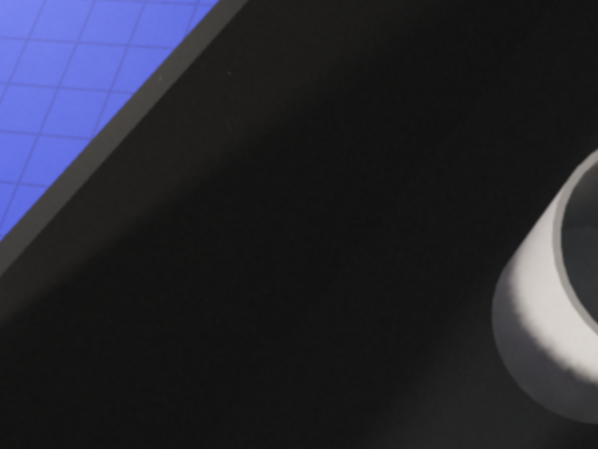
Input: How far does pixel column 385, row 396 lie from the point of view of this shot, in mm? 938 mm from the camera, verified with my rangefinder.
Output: 938 mm.
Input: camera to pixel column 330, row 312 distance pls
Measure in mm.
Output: 984 mm.
